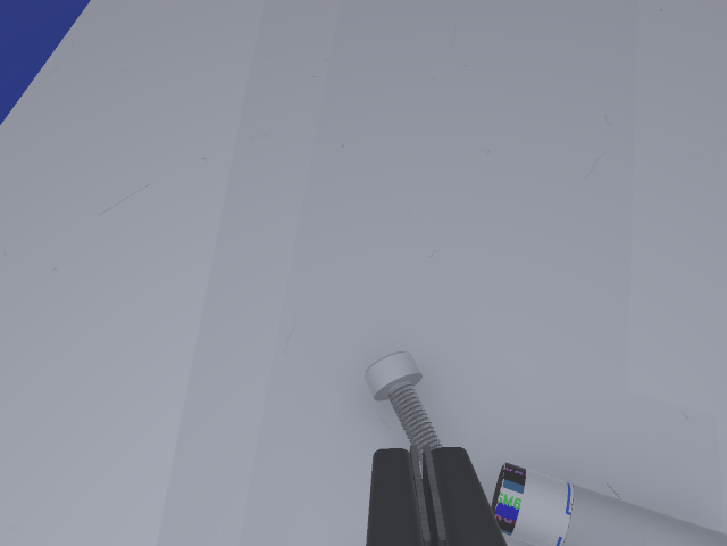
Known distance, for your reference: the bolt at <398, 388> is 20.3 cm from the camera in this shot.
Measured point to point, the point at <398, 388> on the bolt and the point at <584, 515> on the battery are 6.9 cm apart.
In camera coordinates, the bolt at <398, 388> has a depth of 20.3 cm.
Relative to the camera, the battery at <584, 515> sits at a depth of 17.2 cm.
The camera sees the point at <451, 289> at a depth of 23.3 cm.
